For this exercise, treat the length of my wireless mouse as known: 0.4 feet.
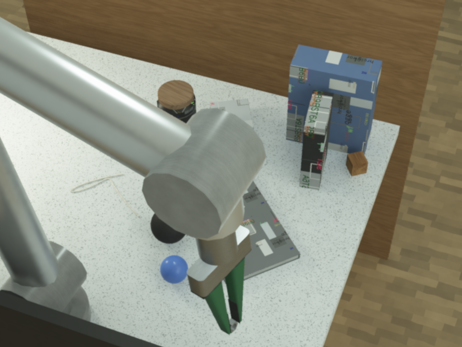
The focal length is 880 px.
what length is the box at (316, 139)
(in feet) 0.6
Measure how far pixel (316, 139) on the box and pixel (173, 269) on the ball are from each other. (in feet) 1.1
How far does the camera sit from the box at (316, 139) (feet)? 5
